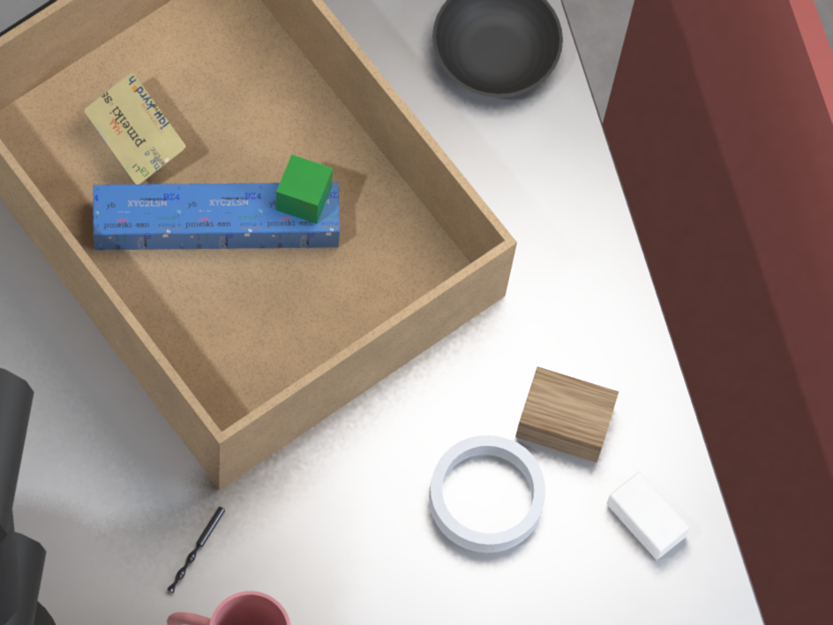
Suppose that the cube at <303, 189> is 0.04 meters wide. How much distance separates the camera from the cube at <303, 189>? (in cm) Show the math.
Real size: about 4.0 cm, as given
Edges: (281, 180), (327, 197)
Size in the image = sqrt((327 - 281)^2 + (197 - 180)^2) = 49 px
Focal length: about 3380 px
Distance = focal length * real size / size in the image = 3380 * 4.0 / 49 = 275.9 cm
